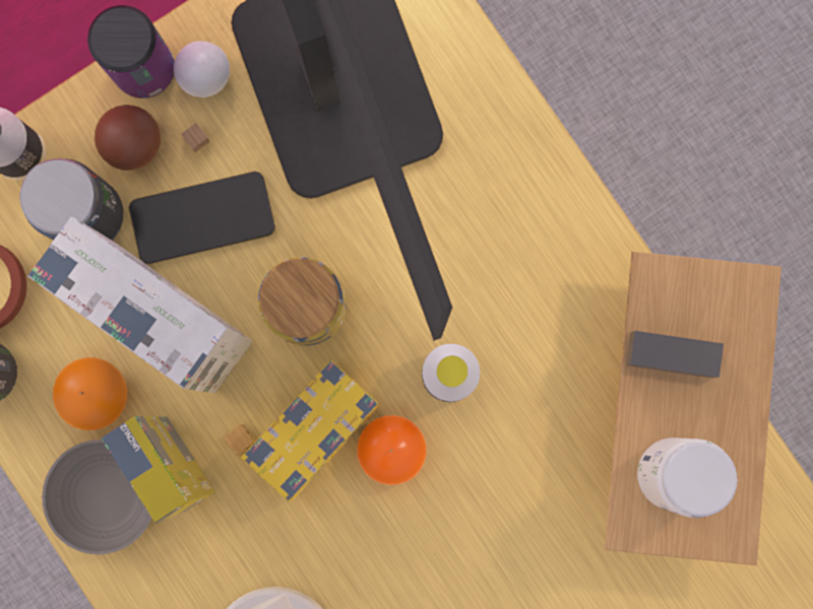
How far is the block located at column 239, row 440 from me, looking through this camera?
1.48 metres.
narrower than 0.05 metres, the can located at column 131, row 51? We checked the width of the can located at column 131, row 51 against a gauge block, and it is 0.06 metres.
No.
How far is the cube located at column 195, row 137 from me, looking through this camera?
1.42 metres.
